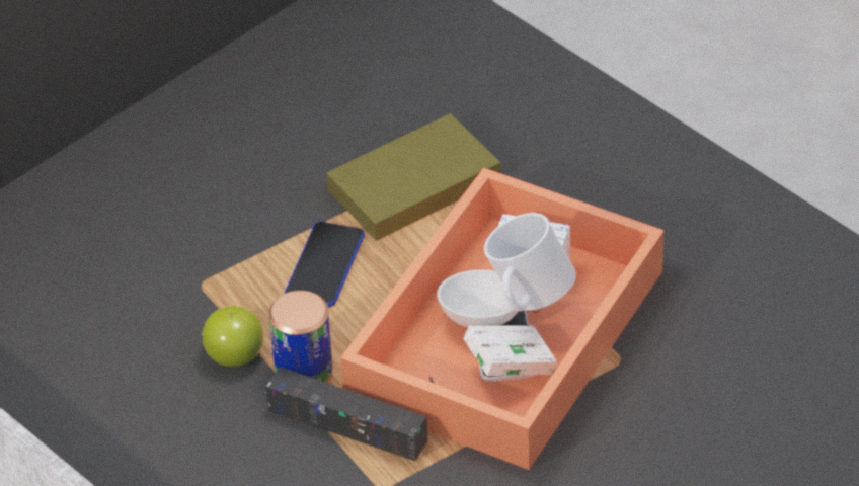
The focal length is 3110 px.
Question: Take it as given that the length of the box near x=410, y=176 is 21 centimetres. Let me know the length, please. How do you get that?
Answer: Physical size ≈ 21.0 cm (from the question)
No estimate is needed, so the answer is 21.0 cm.
